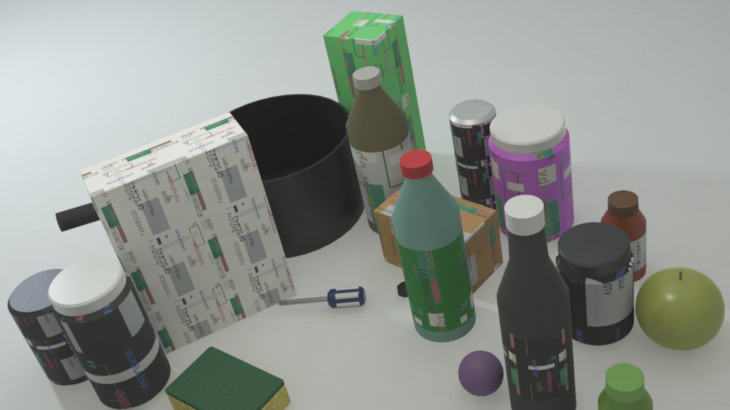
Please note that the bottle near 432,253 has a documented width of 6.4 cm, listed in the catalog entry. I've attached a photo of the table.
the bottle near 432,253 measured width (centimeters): 6.4
